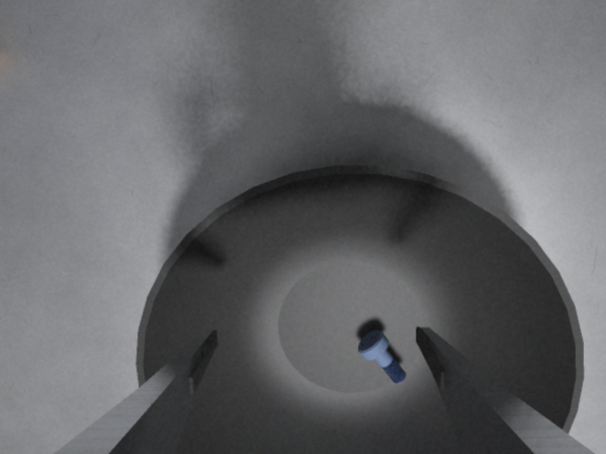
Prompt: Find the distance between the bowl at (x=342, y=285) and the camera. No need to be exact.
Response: It's roughly 0.2 metres from the lens.

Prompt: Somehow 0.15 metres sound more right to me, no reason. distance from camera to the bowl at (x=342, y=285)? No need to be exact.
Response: I'd say 0.2 metres.

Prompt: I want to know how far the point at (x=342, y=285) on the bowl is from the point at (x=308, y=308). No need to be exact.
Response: Roughly 0.02 metres in a straight line.

